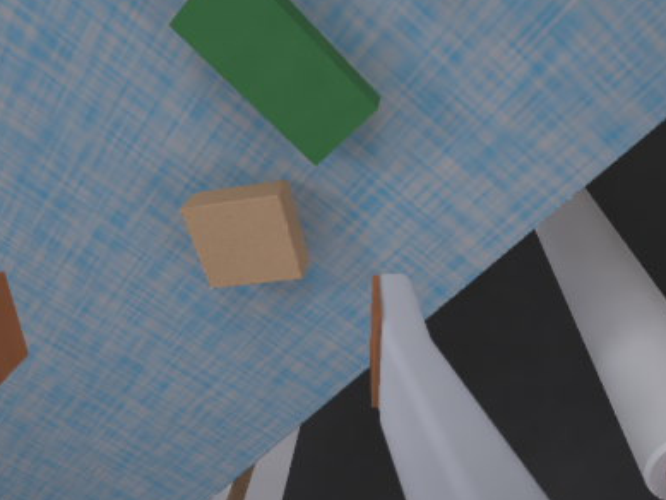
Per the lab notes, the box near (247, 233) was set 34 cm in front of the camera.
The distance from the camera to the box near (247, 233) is 34 cm.
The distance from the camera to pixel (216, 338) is 43 cm.
